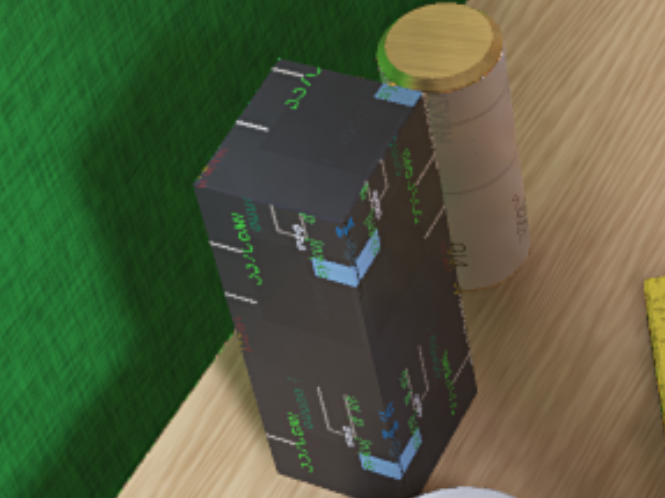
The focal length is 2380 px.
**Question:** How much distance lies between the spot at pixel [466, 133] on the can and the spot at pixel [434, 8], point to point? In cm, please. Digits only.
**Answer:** 5.6

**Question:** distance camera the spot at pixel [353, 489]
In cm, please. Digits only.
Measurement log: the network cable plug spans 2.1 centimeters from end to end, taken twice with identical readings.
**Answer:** 100.7

